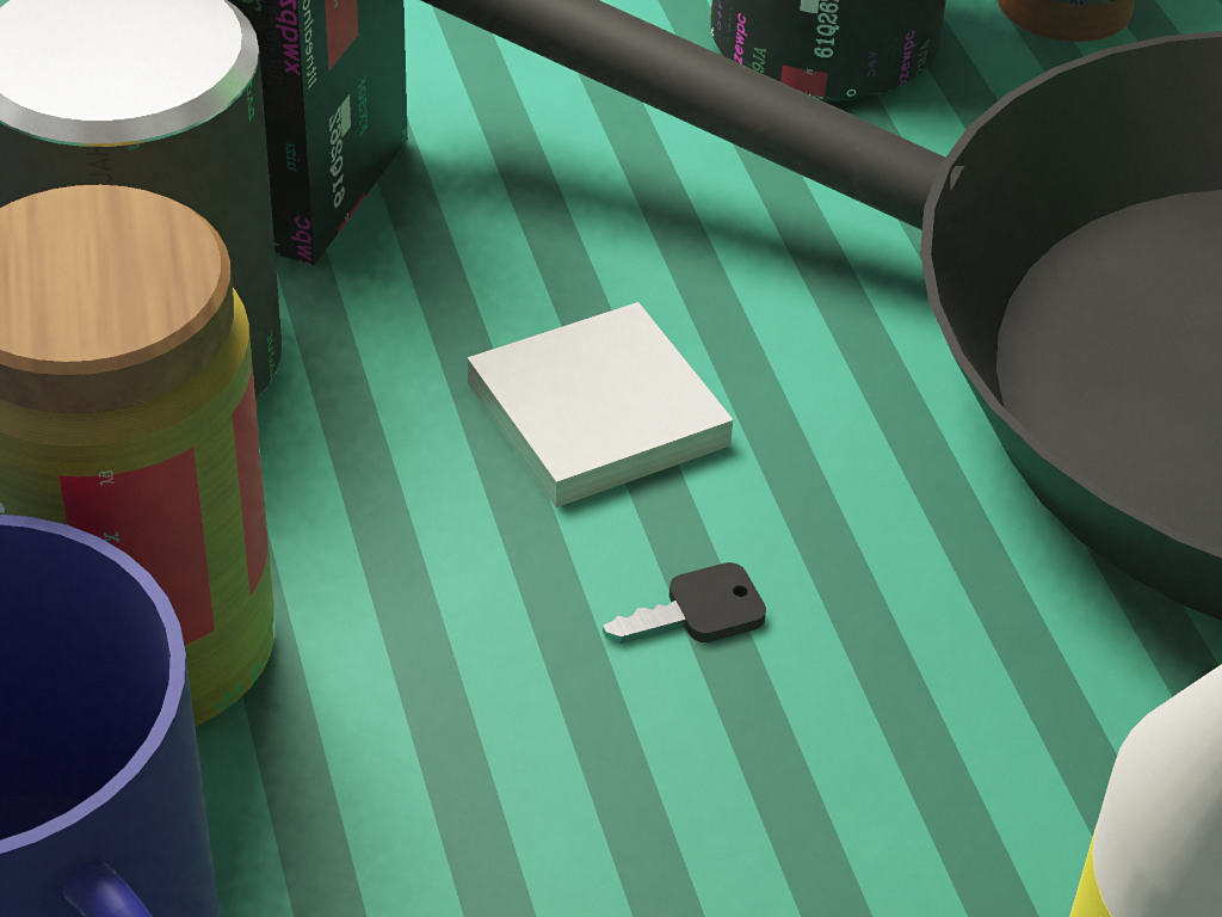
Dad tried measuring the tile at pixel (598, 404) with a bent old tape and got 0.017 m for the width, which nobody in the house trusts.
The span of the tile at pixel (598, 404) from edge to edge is 0.056 m.
